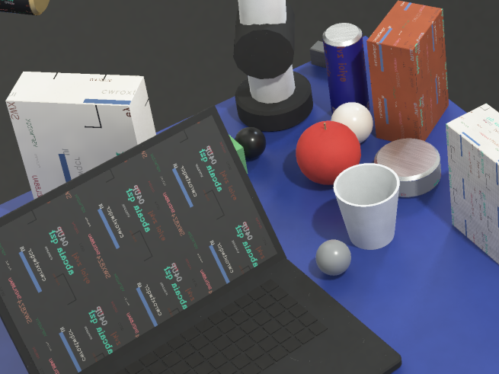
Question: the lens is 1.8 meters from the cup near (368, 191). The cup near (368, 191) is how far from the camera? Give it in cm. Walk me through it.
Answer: Depth ≈ 180.0 cm (from the question)
There's nothing to calculate: the depth is 180.0 cm.
